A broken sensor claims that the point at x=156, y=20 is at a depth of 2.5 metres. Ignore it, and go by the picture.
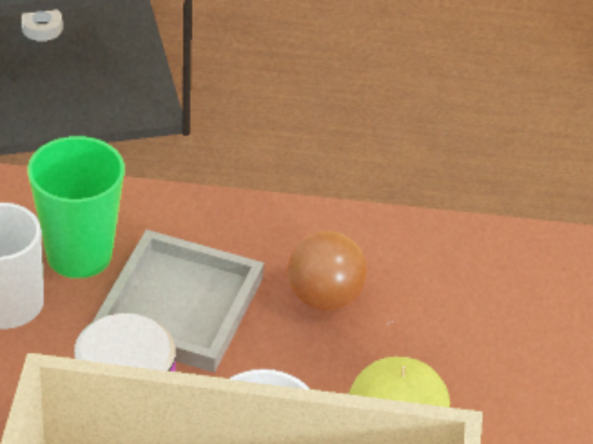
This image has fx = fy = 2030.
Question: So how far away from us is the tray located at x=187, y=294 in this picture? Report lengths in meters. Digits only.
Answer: 1.68

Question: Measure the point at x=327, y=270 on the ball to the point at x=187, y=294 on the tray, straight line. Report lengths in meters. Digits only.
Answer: 0.13

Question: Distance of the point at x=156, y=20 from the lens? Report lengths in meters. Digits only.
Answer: 3.08

